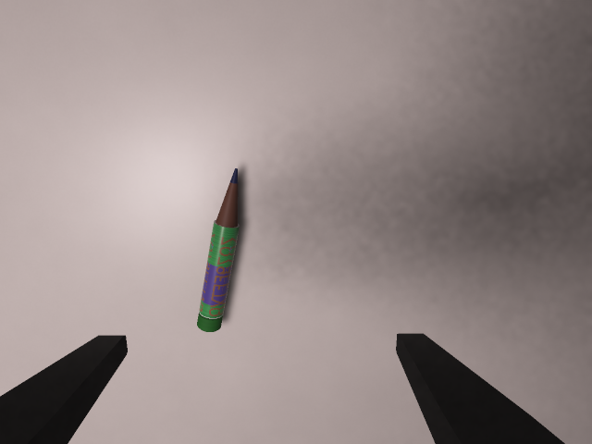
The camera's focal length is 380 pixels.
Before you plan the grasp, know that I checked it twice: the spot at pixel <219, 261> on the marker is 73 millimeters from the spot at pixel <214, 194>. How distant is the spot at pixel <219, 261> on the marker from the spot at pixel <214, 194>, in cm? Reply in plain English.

Going straight from the spot at pixel <219, 261> on the marker to the spot at pixel <214, 194> covers 7.3 cm.

